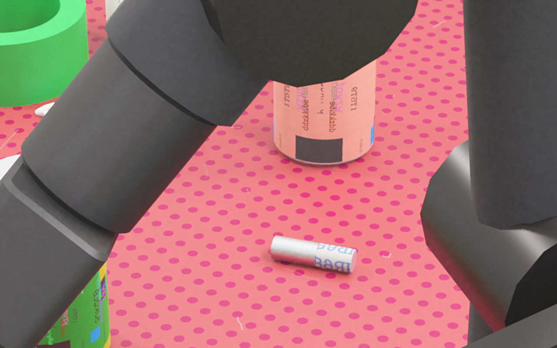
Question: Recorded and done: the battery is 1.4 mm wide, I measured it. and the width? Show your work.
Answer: 1.4 mm can't be right, so I'll go by the picture.
Depth: about 119.5 cm
Endpoints: (311, 265), (315, 242)
Size in the image = sqrt((315 - 311)^2 + (265 - 242)^2) = 23 px
Focal length: about 2000 px
True size = depth * size in the image / focal length = 119.5 * 23 / 2000 = 1.4 cm
